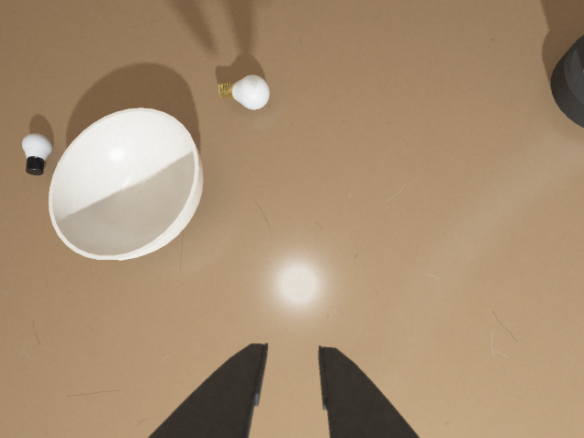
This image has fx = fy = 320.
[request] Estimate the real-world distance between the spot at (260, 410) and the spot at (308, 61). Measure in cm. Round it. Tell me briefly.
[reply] That's roughly 30 cm.
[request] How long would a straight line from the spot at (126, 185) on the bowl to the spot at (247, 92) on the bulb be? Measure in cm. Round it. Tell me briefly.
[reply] approx 14 cm
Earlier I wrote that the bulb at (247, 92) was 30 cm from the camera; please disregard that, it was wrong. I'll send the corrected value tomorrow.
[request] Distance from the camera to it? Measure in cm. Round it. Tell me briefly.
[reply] About 28 cm from the camera.
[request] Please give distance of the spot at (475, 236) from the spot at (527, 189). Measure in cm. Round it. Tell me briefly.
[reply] Approximately 5 cm.
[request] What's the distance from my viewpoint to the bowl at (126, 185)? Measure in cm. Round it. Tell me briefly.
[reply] The depth is 30 cm.
